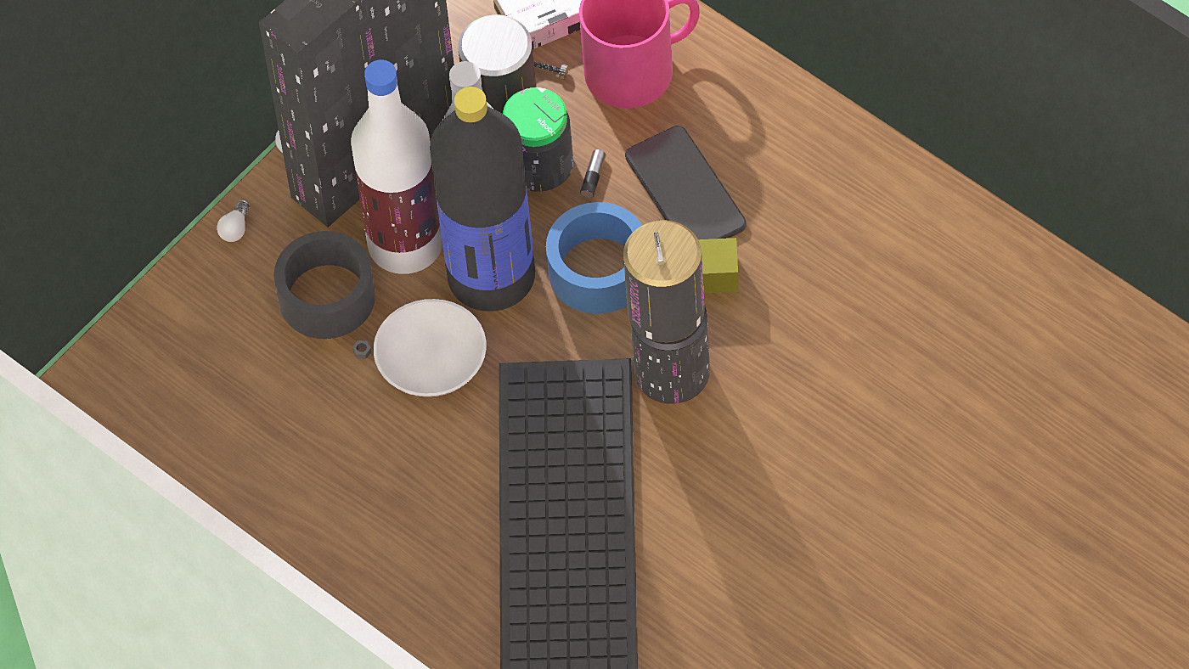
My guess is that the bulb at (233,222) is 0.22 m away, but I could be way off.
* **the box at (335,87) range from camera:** 4.79 m
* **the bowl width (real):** 0.11 m
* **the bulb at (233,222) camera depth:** 4.94 m
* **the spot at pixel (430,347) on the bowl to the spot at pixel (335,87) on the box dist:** 0.28 m
